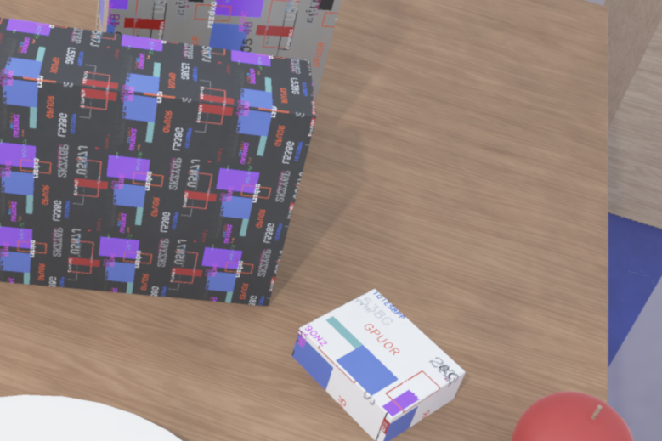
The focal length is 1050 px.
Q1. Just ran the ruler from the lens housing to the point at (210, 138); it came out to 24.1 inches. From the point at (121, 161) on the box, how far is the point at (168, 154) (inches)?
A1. 1.1 inches

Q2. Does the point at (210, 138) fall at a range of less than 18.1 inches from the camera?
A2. no

